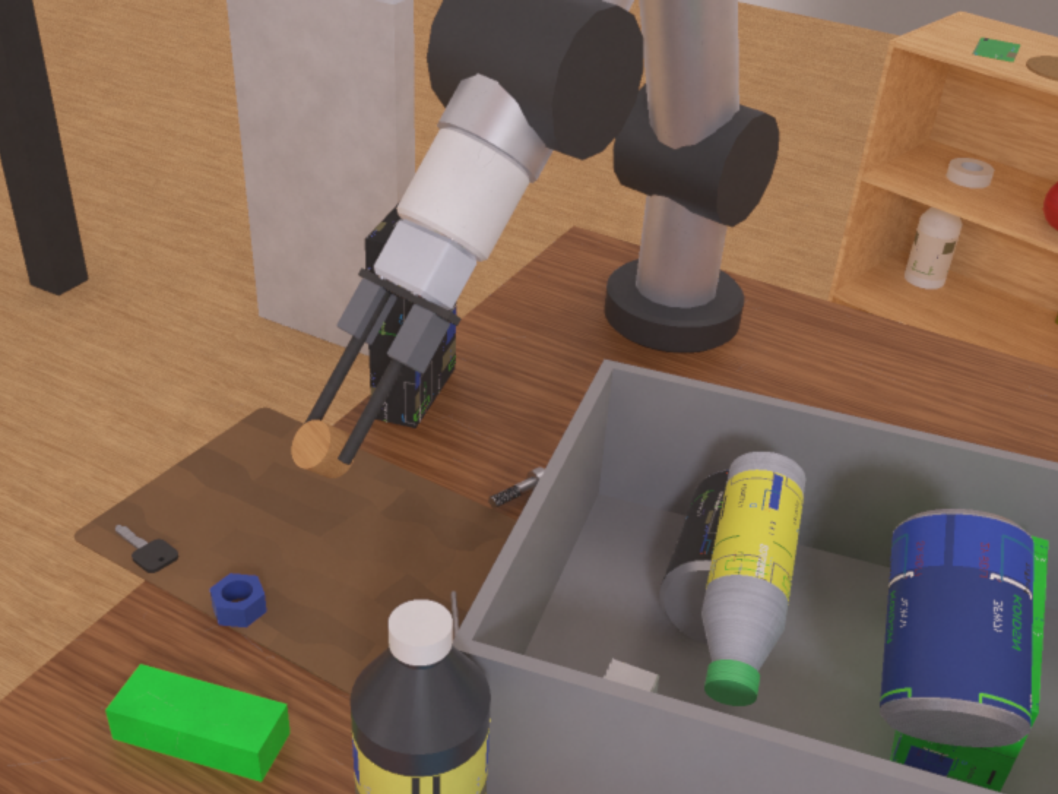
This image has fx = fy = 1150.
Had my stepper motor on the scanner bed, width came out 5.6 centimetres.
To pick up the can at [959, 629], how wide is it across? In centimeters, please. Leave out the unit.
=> 7.2
